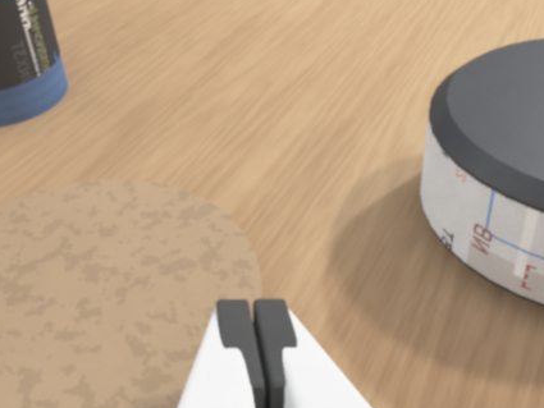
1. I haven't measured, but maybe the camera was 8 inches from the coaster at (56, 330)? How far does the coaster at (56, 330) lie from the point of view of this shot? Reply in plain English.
The coaster at (56, 330) is at a depth of 6 inches.
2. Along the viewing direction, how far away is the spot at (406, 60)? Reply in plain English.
Along the camera's viewing axis, the spot at (406, 60) is 11 inches out.
